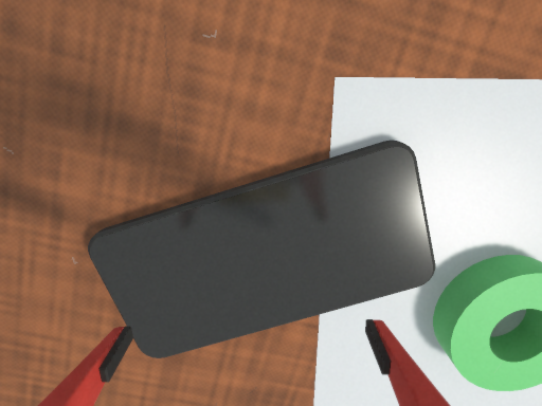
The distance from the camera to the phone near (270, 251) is 16.8 cm.
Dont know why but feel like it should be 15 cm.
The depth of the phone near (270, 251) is 16.8 cm.
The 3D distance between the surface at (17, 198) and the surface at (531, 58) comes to 24 cm.
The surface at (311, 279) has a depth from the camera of 17.3 cm.
